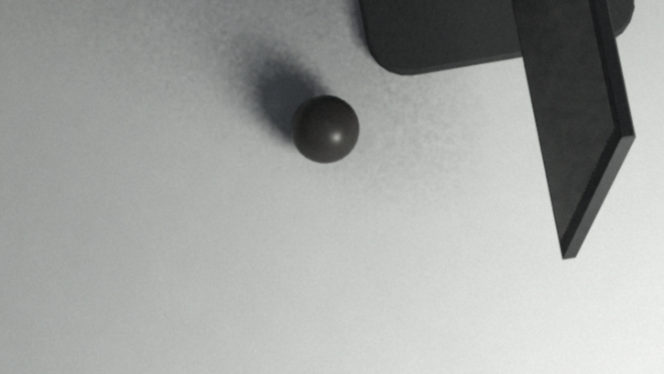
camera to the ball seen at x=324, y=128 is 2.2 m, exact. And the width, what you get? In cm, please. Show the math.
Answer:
Distance = 220.0 cm (your figure)
Opposite edges: (294, 113), (355, 144)
Size in the image = √((355 - 294)² + (144 - 113)²) = 68 px
Focal length ≈ 3620 px
Real size = distance · size in the image / focal length = 220.0 · 68 / 3620 = 4.1 cm
